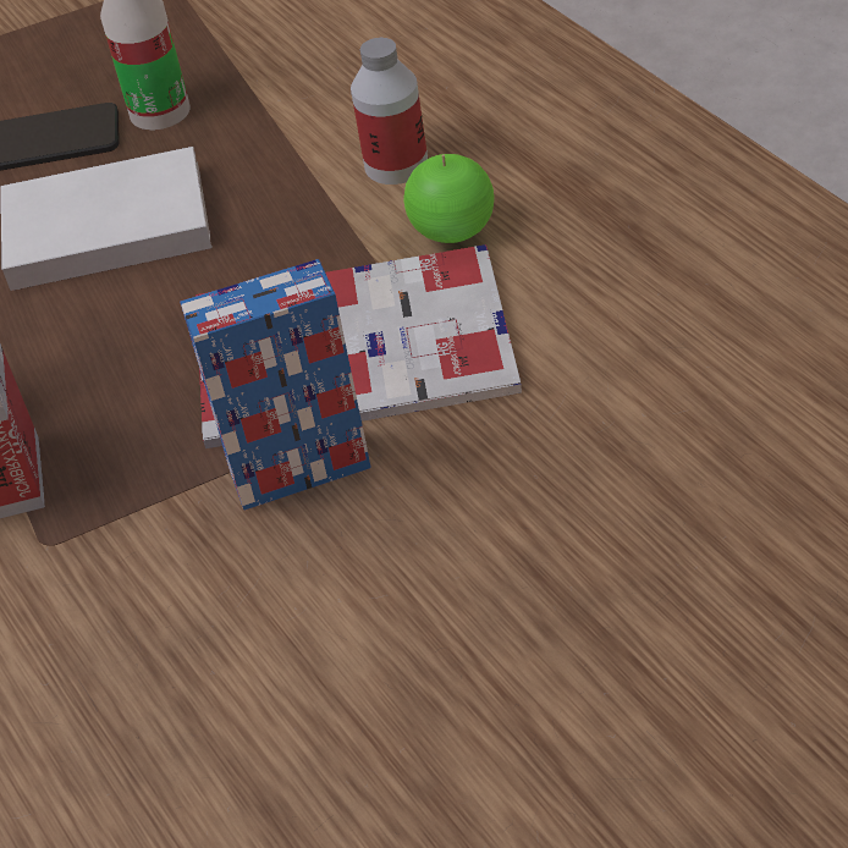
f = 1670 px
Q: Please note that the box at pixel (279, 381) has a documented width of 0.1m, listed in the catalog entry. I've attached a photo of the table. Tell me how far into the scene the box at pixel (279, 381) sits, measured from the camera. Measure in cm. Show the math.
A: Physical span = 10.0 cm (as stated)
Edge pixels: (210, 405), (348, 364)
Apparent span = sqrt((348 - 210)^2 + (405 - 364)^2) = 144 px
Depth = focal length * physical span / apparent span = 1670 * 10.0 / 144 = 116.0 cm
